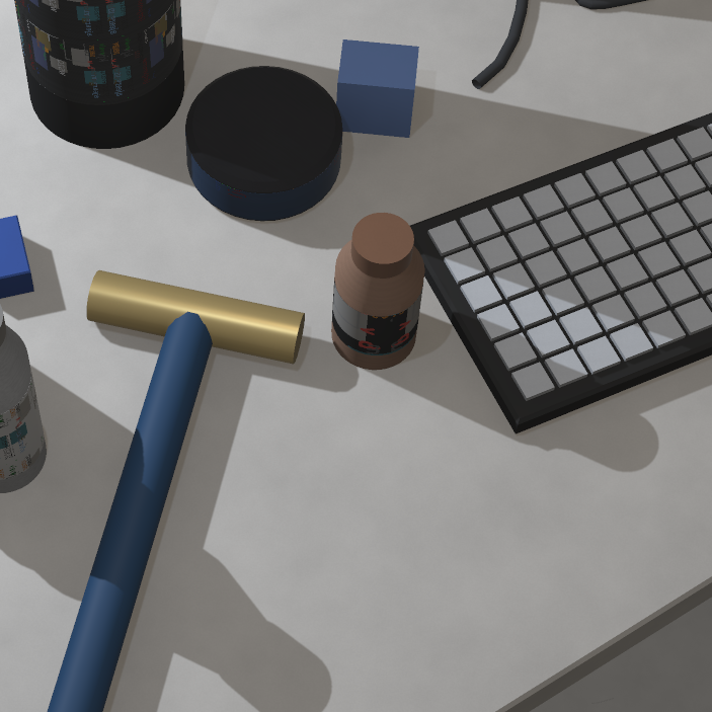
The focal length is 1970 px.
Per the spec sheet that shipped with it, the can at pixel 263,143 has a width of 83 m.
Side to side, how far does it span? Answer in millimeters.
Roughly 83 millimetres. The 83 m figure must have the wrong number or unit.
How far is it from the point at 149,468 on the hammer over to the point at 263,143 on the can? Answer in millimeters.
197 millimetres
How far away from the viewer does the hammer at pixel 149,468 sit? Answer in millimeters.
963 millimetres
